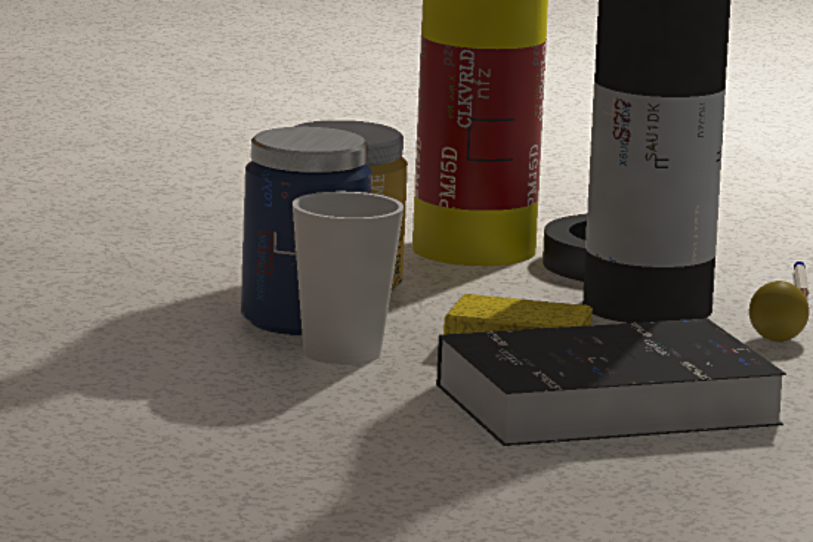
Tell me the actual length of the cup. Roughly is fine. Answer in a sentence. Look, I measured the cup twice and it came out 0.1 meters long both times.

It's 0.1 meters long.

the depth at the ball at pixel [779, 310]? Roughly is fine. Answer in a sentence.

The depth is 2 meters.

